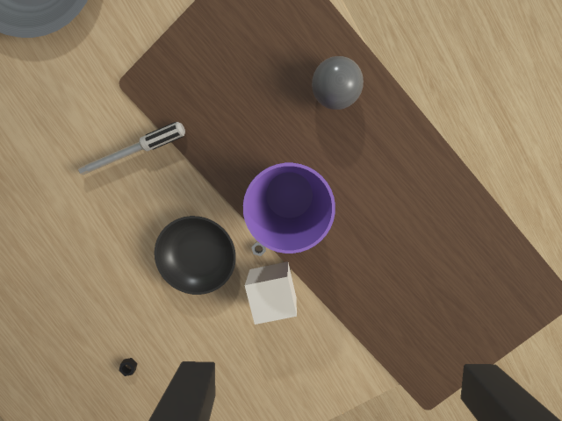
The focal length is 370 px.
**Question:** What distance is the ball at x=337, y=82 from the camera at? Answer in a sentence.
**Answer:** The distance from the camera to the ball at x=337, y=82 is 14.5 inches.

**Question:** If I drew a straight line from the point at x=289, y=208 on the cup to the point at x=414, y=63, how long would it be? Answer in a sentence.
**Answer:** Measured point to point, the point at x=289, y=208 on the cup and the point at x=414, y=63 are 37.7 inches apart.

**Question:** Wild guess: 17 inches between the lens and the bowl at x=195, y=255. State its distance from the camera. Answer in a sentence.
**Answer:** The bowl at x=195, y=255 sits 18.2 inches from the camera.

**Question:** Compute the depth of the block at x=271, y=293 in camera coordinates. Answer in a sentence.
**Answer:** In camera coordinates, the block at x=271, y=293 has a depth of 16.3 inches.

